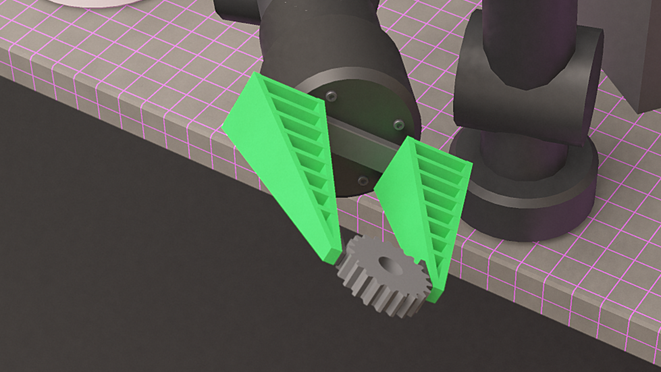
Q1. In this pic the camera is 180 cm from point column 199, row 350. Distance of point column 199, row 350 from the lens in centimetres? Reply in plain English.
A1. 180 cm.

